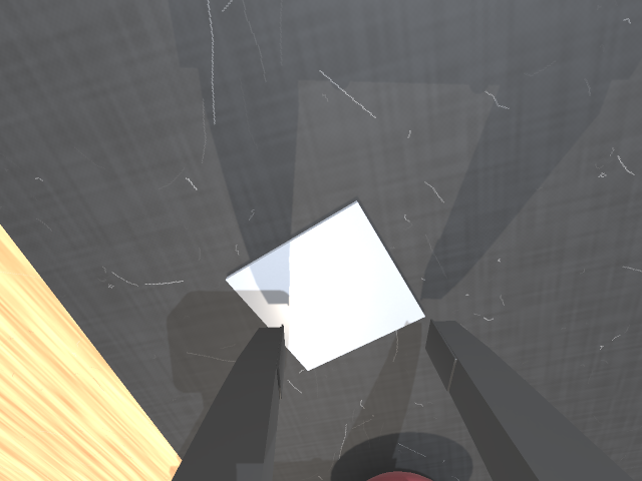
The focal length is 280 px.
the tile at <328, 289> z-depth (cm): 11
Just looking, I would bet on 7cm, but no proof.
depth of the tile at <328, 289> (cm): 11
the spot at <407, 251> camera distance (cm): 10.6
